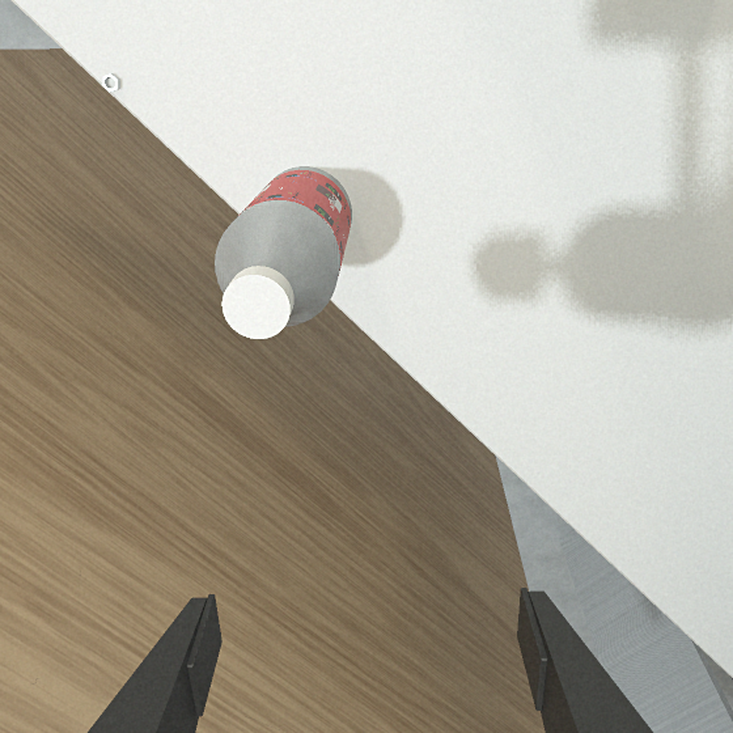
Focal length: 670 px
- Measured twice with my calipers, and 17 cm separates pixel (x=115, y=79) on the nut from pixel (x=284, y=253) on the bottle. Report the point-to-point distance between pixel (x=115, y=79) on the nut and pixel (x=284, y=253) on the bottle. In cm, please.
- 17 cm.
